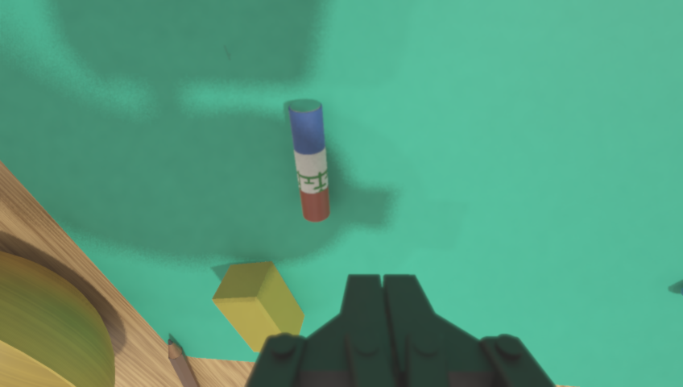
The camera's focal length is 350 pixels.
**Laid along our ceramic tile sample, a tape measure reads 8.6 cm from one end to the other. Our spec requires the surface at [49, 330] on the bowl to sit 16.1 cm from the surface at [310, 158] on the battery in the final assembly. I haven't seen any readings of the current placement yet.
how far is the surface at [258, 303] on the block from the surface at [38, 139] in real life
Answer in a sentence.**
The segment joining the surface at [258, 303] on the block and the surface at [38, 139] has a length of 11.3 cm.

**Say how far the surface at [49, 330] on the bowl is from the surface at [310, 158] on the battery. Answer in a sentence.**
The 3D distance between the surface at [49, 330] on the bowl and the surface at [310, 158] on the battery comes to 15.8 cm.

